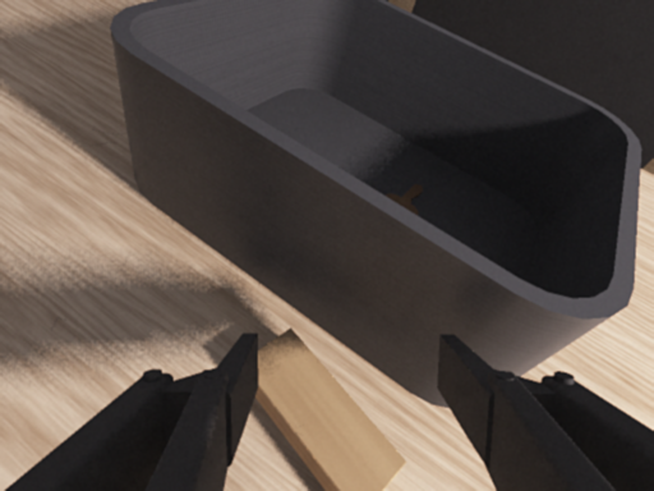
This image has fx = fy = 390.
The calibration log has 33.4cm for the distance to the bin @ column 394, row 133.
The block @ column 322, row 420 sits 15.7cm from the camera.
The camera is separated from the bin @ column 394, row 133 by 33.4cm.
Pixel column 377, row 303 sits 16.5cm from the camera.
